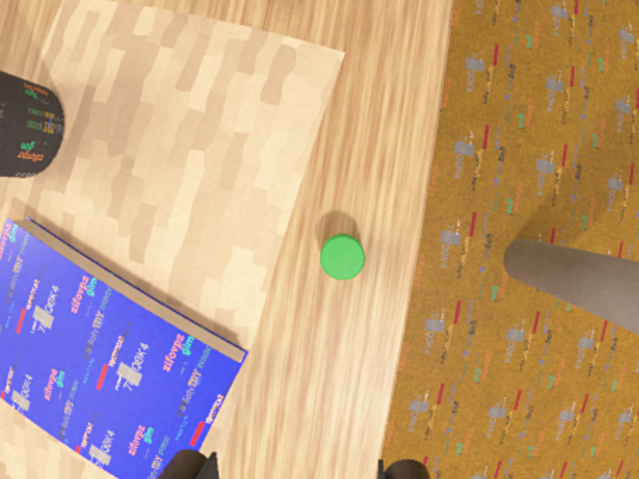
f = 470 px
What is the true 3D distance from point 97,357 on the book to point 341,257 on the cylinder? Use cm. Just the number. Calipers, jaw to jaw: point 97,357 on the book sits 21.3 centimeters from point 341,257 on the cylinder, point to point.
21.3
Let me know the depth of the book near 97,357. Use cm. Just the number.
34.1
